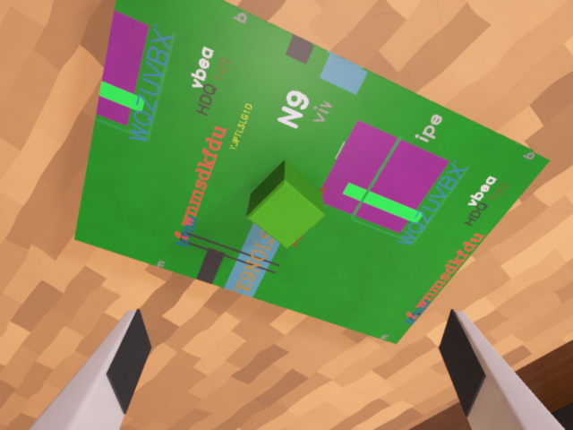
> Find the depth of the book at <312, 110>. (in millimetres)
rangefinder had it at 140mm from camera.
140mm
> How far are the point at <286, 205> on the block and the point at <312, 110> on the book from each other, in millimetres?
about 38mm
